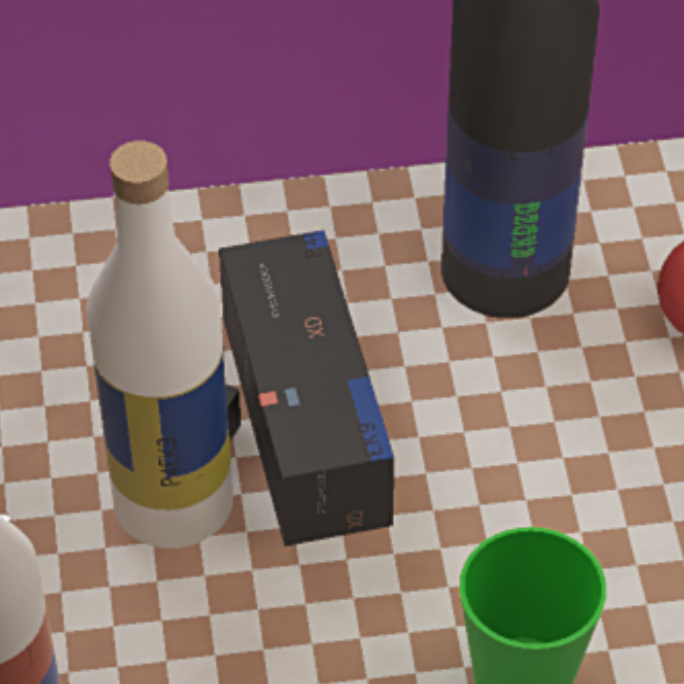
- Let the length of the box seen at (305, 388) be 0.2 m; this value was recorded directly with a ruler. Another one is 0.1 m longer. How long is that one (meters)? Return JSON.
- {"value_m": 0.3}
